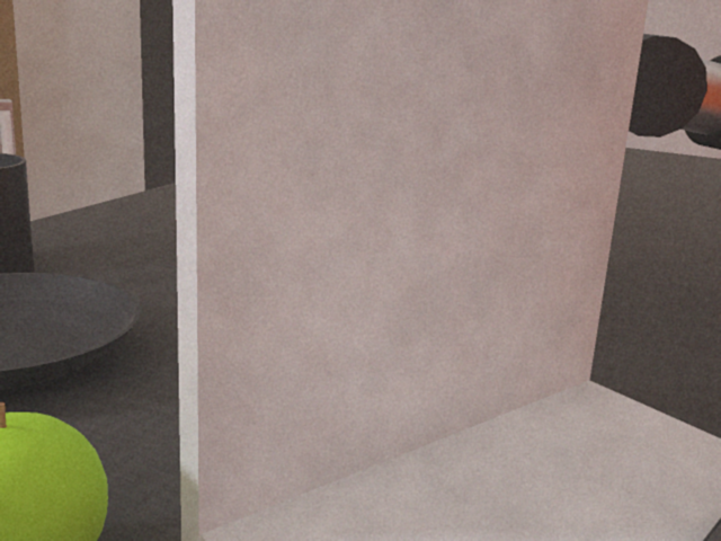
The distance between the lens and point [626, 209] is 109 centimeters.
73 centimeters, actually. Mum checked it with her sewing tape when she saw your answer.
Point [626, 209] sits 73 centimeters from the camera.
